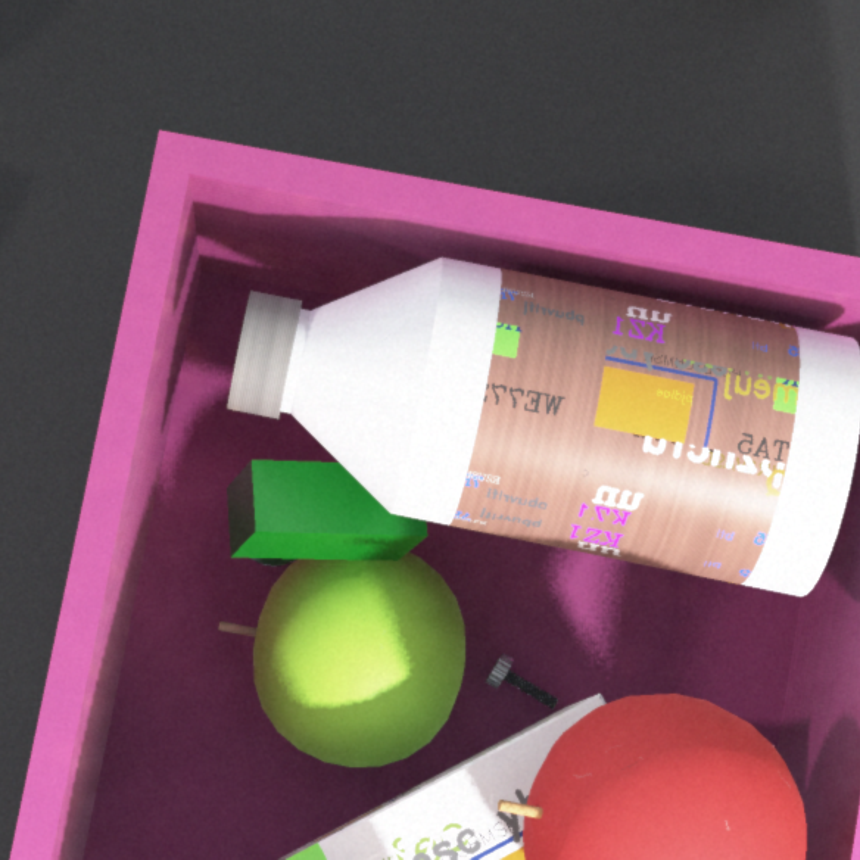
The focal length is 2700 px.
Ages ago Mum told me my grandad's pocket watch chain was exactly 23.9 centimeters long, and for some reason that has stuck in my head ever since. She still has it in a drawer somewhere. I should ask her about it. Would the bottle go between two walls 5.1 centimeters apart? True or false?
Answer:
false
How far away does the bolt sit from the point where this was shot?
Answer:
74.3 centimeters
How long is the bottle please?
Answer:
14.7 centimeters
